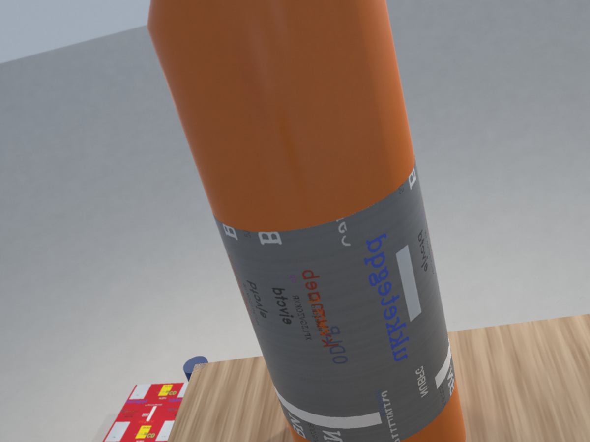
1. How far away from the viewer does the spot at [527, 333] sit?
38.4 cm
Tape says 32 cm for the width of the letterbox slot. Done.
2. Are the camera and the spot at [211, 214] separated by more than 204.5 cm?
no
